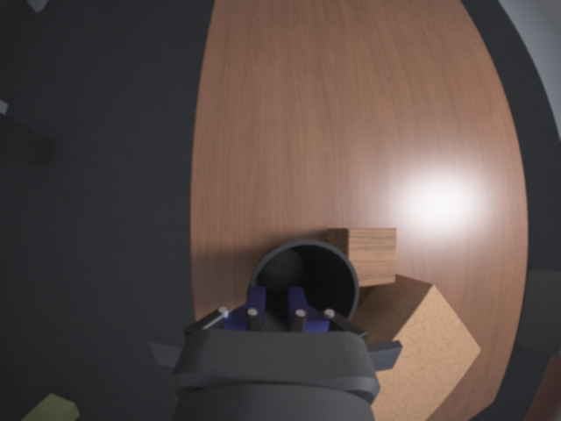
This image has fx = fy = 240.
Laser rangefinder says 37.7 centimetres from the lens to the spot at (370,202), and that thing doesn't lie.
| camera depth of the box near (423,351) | 25.4 centimetres. |
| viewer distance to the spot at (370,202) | 37.7 centimetres. |
